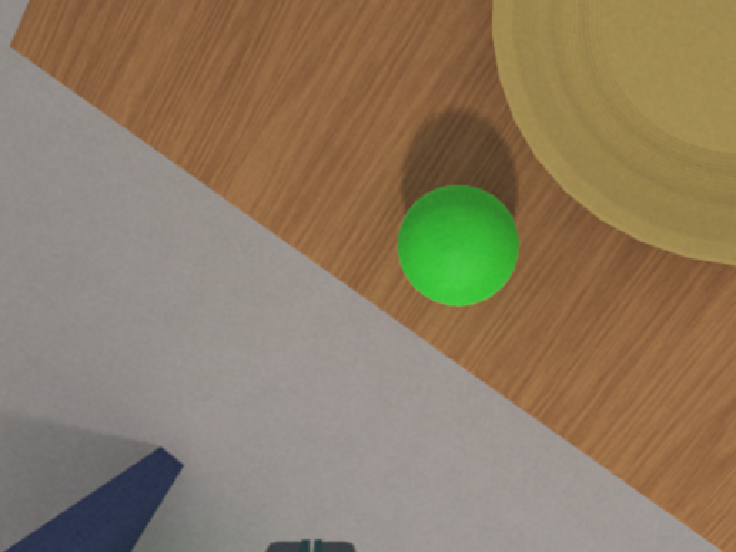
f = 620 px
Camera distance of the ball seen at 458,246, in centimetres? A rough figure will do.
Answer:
about 27 cm
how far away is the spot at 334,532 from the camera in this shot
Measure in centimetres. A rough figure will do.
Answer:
about 129 cm
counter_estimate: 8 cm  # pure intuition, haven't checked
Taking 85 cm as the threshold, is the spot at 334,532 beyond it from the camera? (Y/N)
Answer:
Y
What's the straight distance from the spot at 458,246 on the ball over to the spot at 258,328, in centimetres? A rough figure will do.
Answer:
about 105 cm
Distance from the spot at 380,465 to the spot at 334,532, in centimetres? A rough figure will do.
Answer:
about 18 cm
